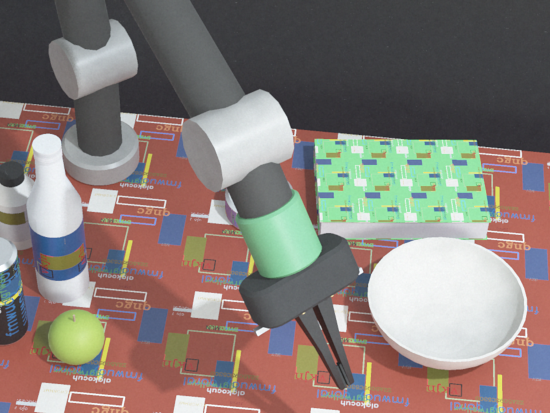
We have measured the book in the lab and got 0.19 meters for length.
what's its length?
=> The true length of the book, not its pixel size, is 0.19 meters.
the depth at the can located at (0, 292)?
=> Seen from the camera, the can located at (0, 292) lies at a depth of 1.35 meters.
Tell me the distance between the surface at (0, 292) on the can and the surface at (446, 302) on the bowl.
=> Measured in 3D, the distance from the surface at (0, 292) on the can to the surface at (446, 302) on the bowl is 0.46 meters.
